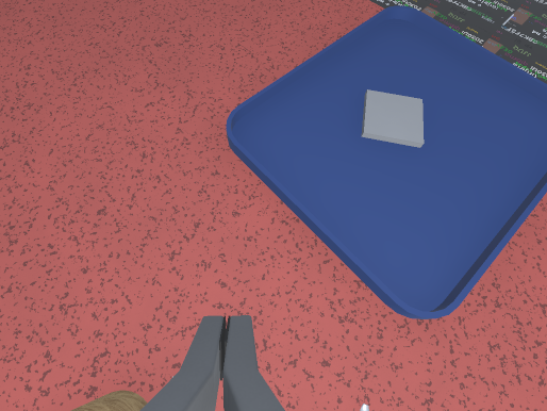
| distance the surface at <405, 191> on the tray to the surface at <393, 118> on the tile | 3.2 inches |
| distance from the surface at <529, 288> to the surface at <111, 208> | 14.5 inches |
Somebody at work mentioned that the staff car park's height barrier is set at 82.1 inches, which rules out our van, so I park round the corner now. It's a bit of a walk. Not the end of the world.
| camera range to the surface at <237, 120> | 11.8 inches |
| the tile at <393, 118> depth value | 12 inches |
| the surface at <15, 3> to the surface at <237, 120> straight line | 14.3 inches |
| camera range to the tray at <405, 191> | 11 inches |
